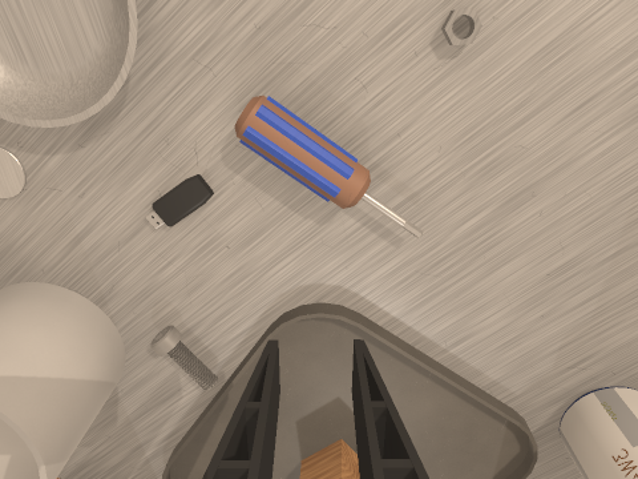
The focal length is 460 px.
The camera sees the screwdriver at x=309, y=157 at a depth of 18.8 cm.
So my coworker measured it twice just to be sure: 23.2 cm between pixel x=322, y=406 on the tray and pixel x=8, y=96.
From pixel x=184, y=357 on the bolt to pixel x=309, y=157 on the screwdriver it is 14 cm.
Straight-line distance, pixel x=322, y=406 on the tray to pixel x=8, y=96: 23.2 cm.
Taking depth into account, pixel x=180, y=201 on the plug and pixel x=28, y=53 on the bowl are 9.2 cm apart.
